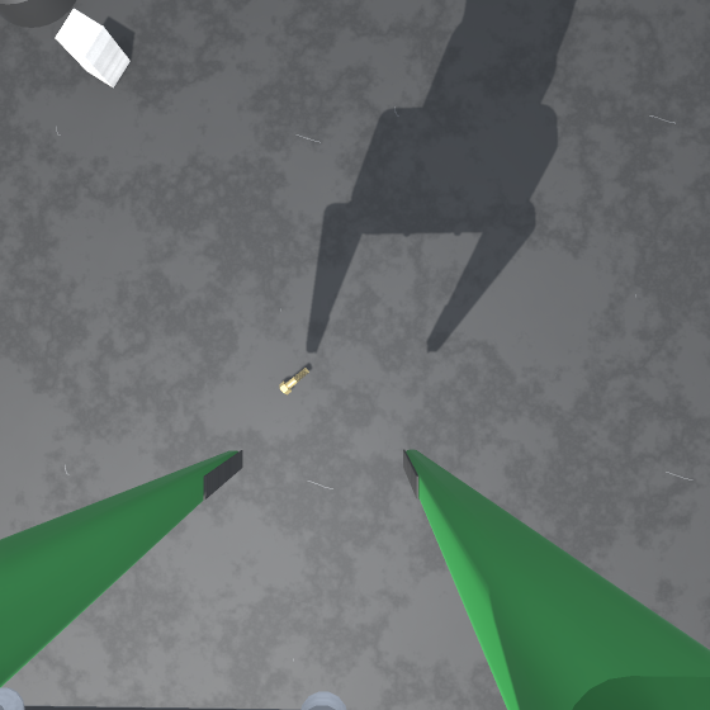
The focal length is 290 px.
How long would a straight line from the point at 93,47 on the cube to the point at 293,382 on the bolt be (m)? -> 0.31
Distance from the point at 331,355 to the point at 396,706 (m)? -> 0.3
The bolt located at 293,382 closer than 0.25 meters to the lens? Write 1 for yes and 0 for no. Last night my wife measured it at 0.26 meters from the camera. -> 0
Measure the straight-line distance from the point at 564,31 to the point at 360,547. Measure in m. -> 0.51
